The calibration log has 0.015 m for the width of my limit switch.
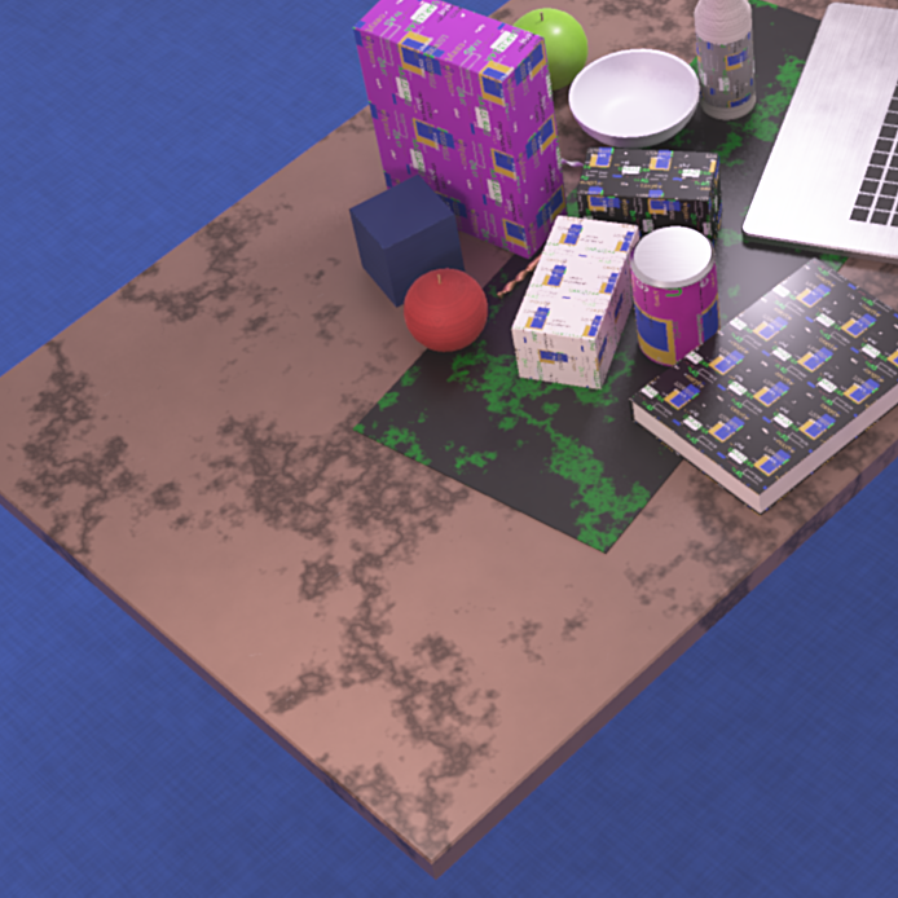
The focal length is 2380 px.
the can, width around 0.07 m
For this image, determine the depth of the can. around 2.05 m
